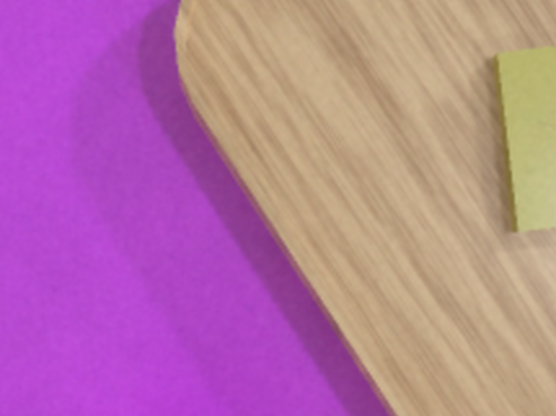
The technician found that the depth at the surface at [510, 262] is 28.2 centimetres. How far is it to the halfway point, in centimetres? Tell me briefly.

That would be 14.1 cm.

